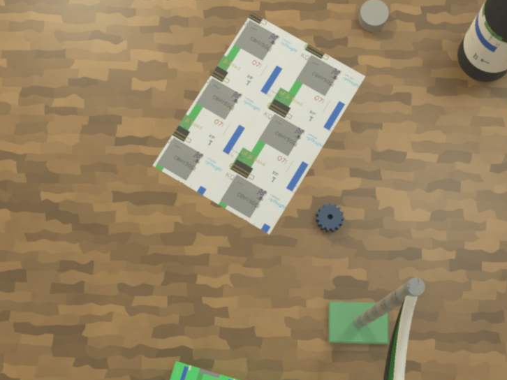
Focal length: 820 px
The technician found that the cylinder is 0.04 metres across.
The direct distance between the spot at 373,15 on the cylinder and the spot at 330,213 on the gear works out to 0.3 metres.
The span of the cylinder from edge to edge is 0.04 metres.
